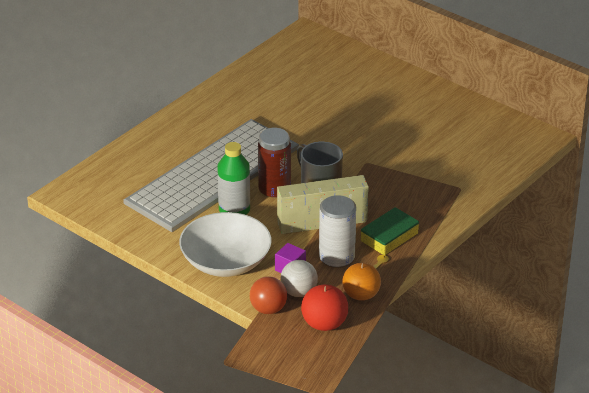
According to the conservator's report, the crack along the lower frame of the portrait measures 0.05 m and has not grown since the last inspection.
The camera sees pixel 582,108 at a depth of 3.6 m.
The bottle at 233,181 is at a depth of 3.4 m.
